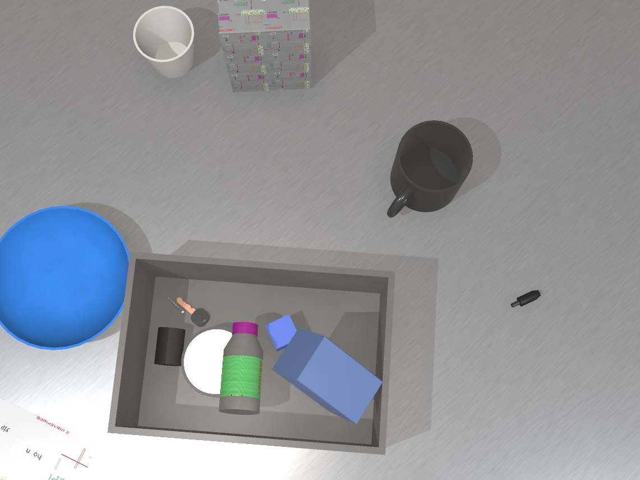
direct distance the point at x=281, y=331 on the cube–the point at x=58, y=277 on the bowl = 11.7 inches
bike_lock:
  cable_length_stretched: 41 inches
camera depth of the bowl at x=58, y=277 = 40.6 inches
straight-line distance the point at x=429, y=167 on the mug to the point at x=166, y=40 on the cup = 15.4 inches
